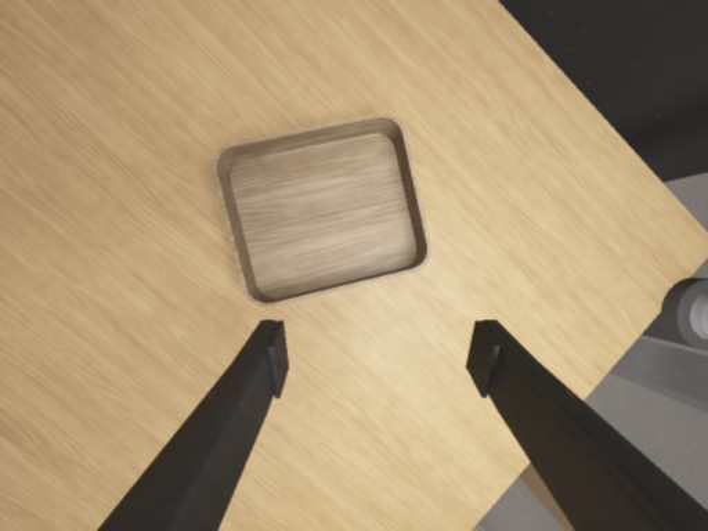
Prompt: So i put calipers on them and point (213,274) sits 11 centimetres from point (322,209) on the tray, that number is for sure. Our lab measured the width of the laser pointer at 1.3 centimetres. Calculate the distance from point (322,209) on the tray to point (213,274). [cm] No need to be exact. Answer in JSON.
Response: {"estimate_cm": 11}

